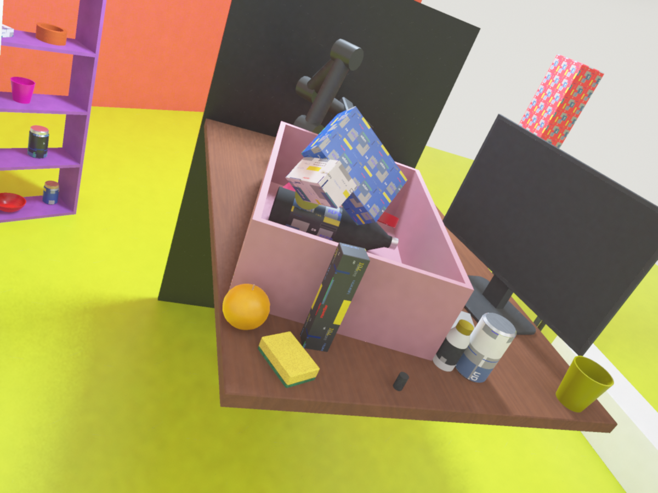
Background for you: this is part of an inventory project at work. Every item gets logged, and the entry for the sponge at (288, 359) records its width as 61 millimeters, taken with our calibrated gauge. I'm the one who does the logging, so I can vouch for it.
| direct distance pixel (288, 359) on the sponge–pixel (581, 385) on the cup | 575 millimeters |
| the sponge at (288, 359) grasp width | 61 millimeters |
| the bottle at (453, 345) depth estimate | 934 millimeters |
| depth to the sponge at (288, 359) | 791 millimeters |
